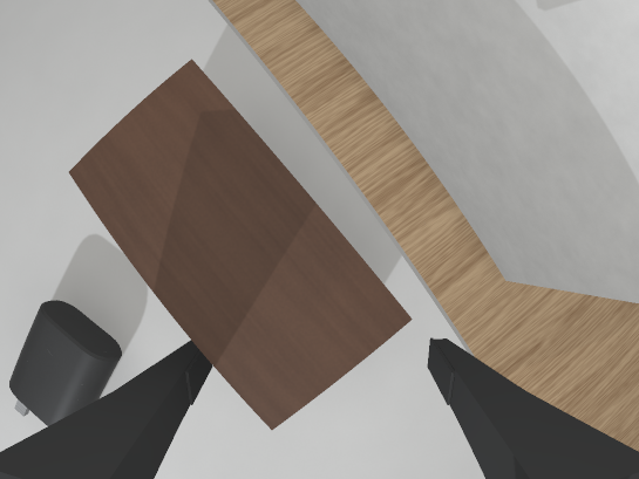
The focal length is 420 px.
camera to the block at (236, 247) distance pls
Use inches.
4.1 inches

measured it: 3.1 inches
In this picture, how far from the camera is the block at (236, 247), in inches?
3.1 inches

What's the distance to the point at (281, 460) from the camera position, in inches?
4.8 inches

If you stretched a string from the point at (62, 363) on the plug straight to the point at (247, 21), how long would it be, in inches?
35.2 inches

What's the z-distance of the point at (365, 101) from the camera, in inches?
32.5 inches

